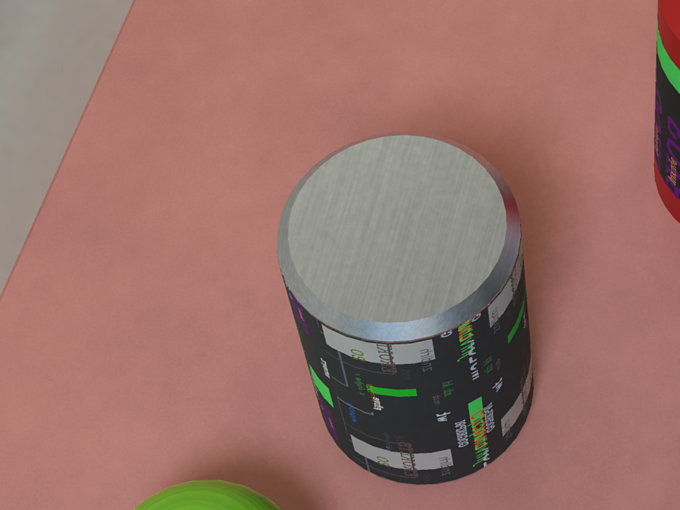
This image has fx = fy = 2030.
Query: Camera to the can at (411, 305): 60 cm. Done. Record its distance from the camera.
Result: 60 cm
